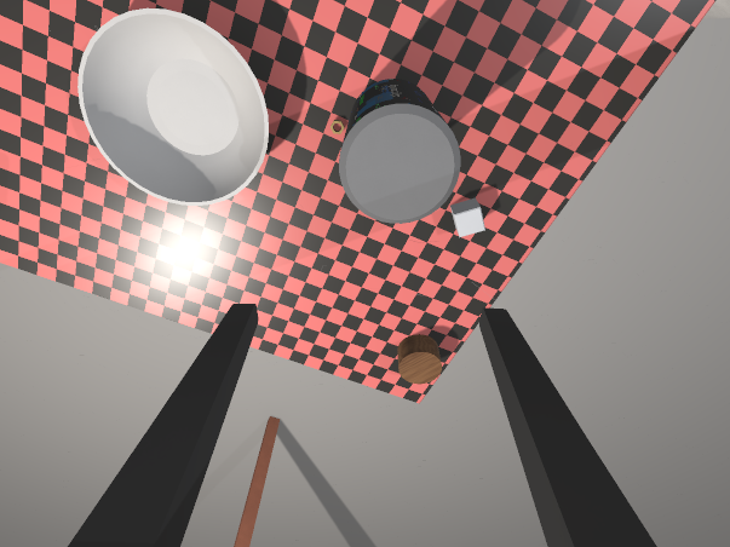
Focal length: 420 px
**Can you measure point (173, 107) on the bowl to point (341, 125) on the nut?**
approximately 13.1 centimeters

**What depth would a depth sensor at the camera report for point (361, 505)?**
approximately 215.5 centimeters

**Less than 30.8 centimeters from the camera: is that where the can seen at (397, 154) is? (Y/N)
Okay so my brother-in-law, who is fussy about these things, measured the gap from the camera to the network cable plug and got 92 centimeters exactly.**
Y

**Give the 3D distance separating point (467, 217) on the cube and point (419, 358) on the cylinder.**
approximately 15.3 centimeters

